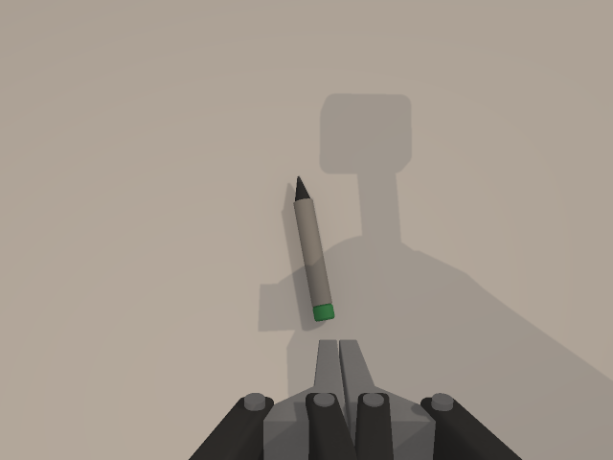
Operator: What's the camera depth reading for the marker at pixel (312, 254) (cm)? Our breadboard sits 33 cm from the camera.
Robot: About 30.4 centimeters
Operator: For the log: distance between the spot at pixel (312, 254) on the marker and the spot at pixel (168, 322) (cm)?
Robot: About 8.9 centimeters
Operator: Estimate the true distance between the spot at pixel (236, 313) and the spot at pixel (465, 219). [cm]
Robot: About 16.2 centimeters
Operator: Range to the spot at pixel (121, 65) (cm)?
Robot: About 31.6 centimeters
